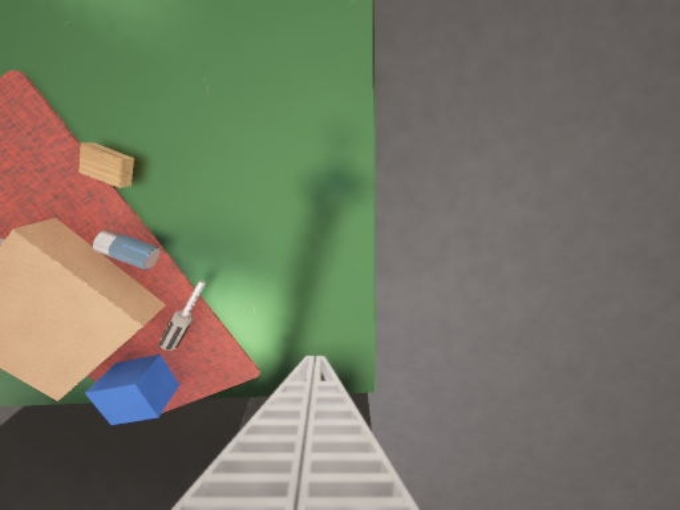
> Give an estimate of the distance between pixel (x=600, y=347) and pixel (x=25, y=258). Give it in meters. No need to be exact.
2.13
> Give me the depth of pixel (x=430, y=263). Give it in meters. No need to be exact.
1.25
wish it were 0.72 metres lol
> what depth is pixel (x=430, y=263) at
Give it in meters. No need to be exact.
1.25
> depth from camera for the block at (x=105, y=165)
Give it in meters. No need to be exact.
0.25
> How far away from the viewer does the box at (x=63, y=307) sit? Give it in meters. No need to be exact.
0.28
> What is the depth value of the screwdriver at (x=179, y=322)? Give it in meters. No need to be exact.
0.31
